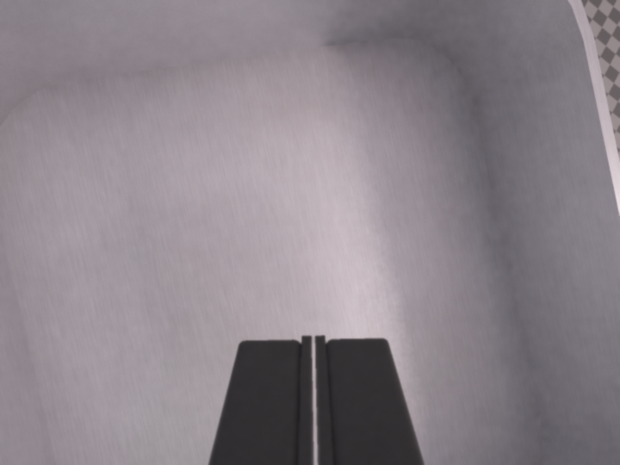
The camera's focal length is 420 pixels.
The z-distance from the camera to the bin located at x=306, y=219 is 9.5 inches.
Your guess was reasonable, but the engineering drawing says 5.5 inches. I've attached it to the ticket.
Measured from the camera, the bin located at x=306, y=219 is 5.5 inches away.
